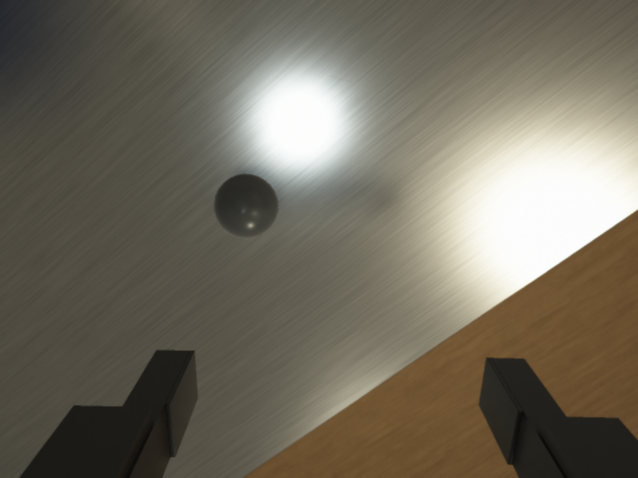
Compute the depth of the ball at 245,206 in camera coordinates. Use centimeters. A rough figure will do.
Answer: 27 cm
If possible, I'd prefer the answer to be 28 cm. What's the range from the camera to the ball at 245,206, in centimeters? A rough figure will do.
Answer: 27 cm
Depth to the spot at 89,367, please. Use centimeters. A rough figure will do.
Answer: 35 cm
